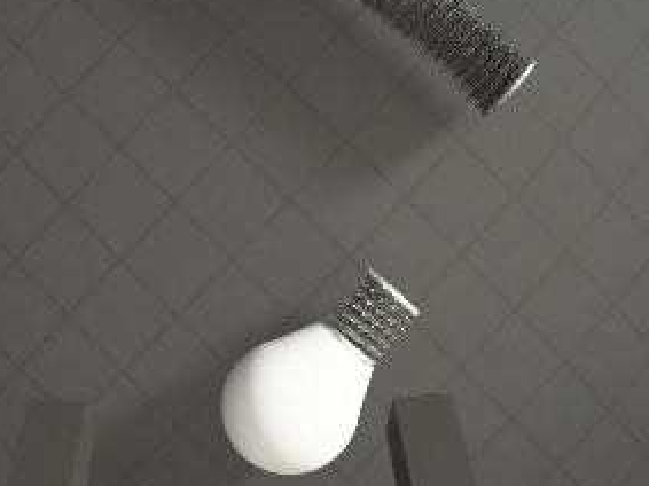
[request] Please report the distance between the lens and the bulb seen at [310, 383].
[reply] 0.15 metres
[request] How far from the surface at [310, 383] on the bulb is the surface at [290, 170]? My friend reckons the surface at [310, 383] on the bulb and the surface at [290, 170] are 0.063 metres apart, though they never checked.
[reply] 0.058 metres
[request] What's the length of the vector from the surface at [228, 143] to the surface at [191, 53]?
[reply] 0.026 metres
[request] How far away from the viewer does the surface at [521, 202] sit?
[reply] 0.182 metres
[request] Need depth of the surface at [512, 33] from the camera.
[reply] 0.181 metres
